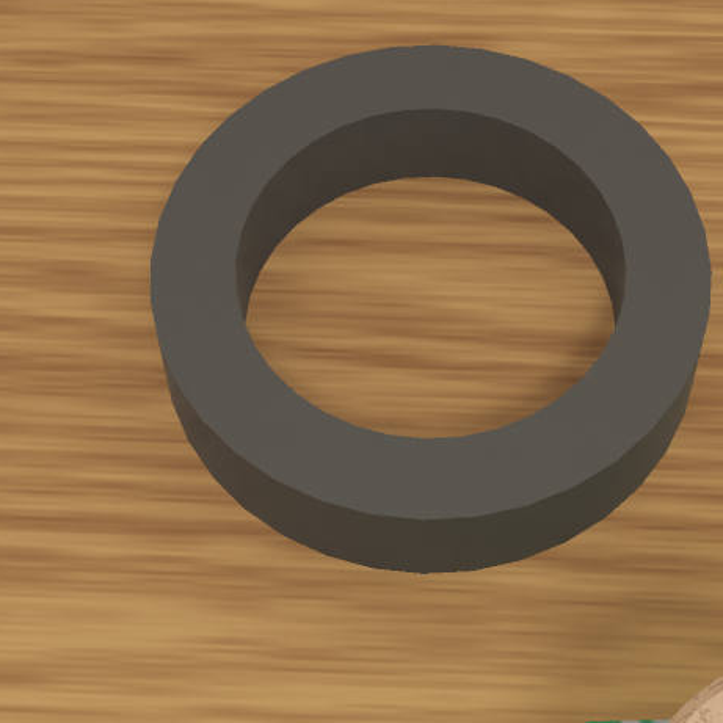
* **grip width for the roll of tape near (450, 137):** 10.7 centimeters
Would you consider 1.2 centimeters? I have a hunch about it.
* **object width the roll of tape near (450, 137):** 10.7 centimeters
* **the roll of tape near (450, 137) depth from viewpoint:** 41.5 centimeters
